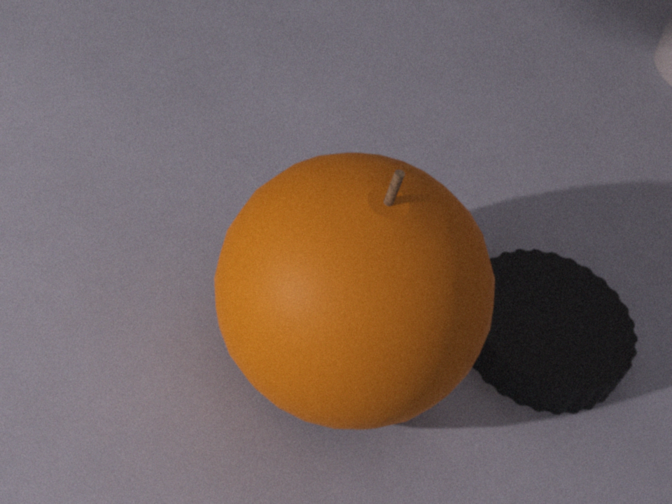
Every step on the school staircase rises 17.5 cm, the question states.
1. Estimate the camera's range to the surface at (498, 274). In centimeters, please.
About 32.9 cm.
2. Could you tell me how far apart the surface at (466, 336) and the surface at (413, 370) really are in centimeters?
About 1.7 cm.
